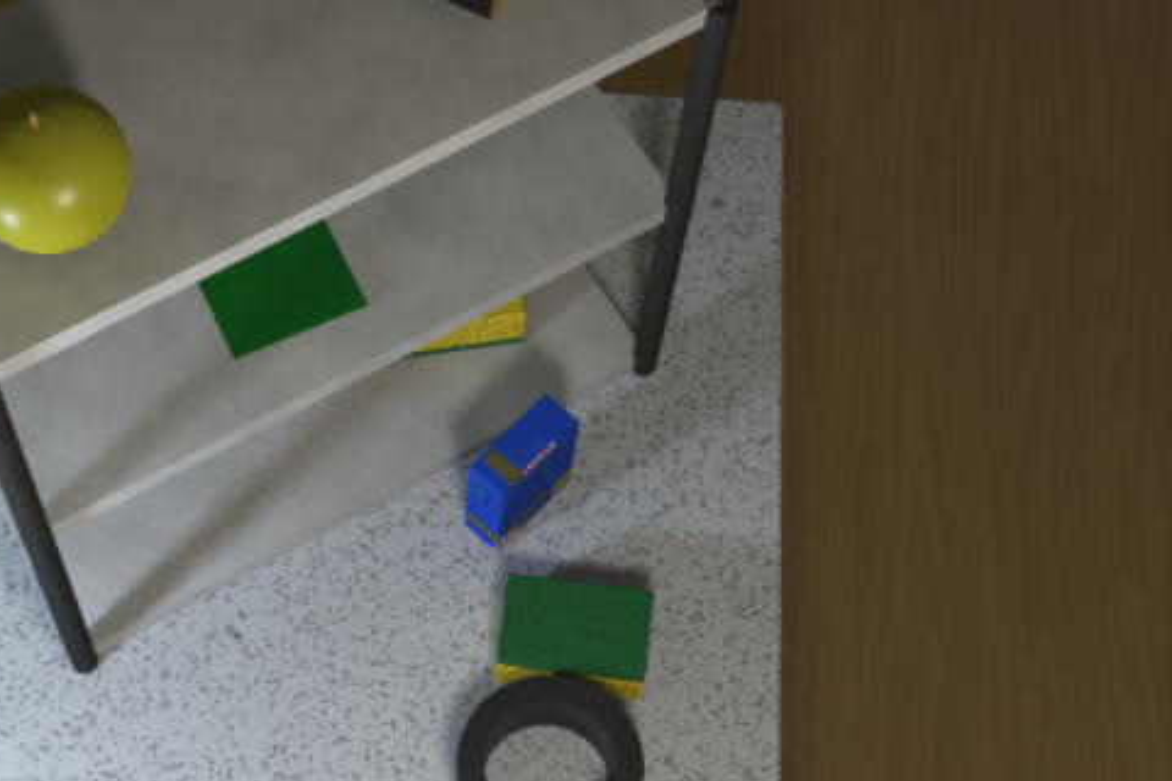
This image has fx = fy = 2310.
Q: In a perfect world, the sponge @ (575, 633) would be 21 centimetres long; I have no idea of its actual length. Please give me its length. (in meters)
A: 0.09 meters.
